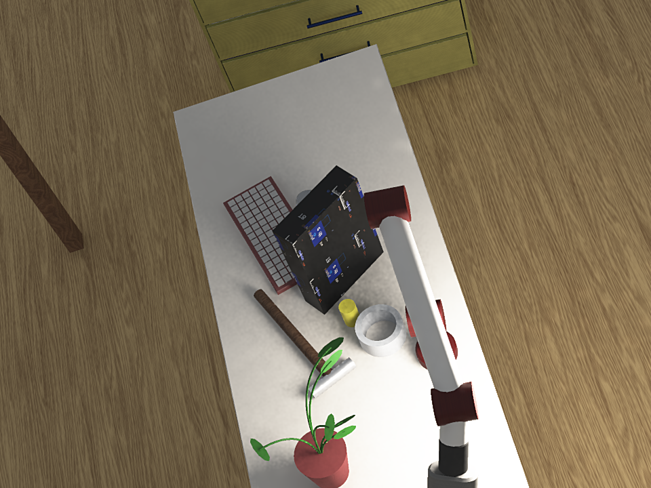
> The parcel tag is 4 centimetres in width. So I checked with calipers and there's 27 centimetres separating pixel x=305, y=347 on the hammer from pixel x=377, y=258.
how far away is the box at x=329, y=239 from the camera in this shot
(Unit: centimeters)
279 centimetres
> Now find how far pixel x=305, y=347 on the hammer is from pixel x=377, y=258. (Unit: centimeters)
27 centimetres
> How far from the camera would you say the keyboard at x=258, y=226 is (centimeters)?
308 centimetres
